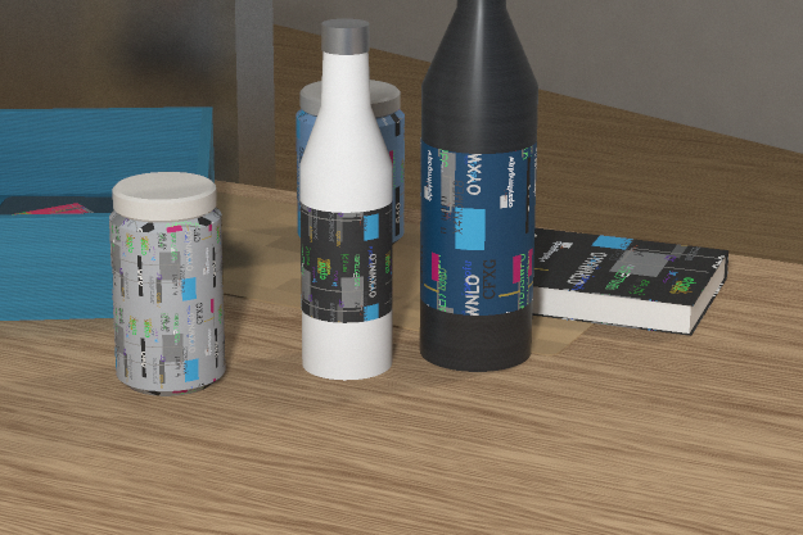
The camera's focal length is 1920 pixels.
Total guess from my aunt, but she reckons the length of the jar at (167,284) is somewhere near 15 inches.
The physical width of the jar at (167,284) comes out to 3 inches.
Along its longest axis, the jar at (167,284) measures 6 inches.
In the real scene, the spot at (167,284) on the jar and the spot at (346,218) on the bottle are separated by 5 inches, point to point.
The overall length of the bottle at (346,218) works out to 9 inches.
